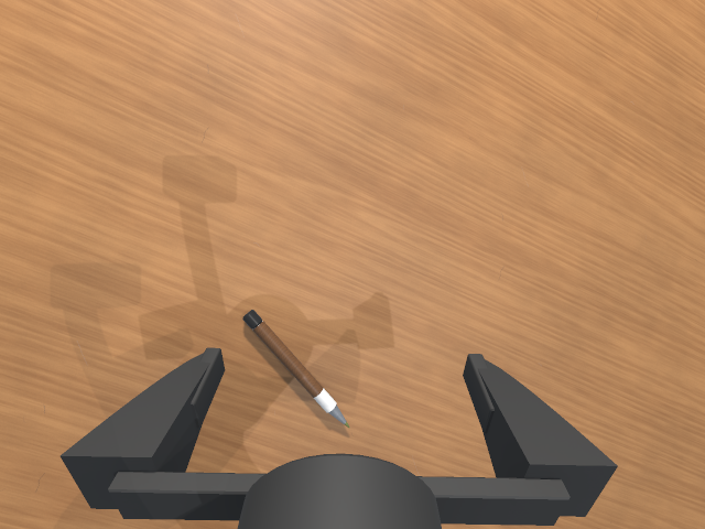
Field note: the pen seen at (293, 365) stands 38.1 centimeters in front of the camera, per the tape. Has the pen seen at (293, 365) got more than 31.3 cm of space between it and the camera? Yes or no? yes
